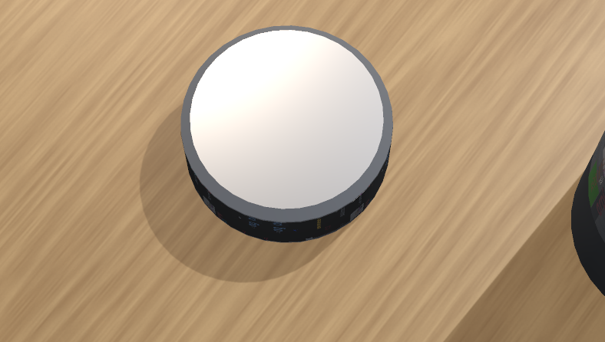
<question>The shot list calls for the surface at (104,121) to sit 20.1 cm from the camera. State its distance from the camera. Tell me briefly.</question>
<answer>Estimated at 62.5 cm.</answer>
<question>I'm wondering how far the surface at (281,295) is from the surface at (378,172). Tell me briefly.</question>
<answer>They're about 6.5 cm apart.</answer>
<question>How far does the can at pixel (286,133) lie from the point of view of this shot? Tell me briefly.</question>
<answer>The depth is 58.5 cm.</answer>
